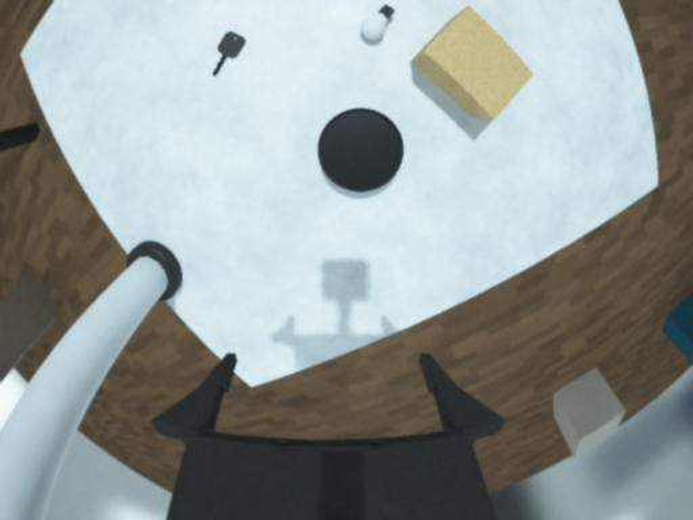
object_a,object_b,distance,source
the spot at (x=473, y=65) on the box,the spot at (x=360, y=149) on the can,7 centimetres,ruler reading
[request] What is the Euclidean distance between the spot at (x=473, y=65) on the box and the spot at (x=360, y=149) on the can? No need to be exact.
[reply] The spot at (x=473, y=65) on the box and the spot at (x=360, y=149) on the can are 7 centimetres apart.
